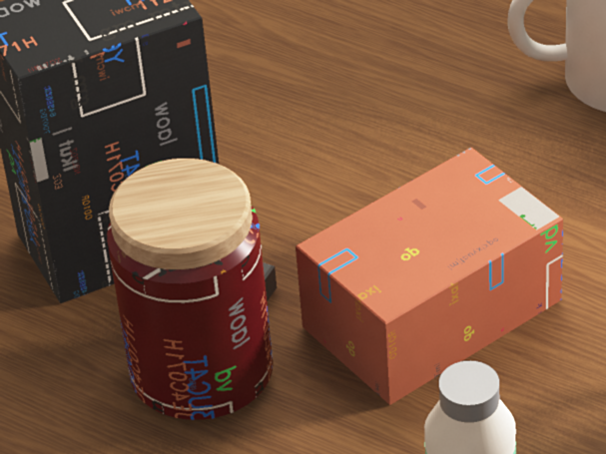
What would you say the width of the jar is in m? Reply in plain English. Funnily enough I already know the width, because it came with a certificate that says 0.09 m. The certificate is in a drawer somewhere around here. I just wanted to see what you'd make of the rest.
That's given as 0.09 m.
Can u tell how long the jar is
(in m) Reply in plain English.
0.17 m.
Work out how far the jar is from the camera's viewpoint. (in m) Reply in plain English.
The camera is 1.45 m from the jar.
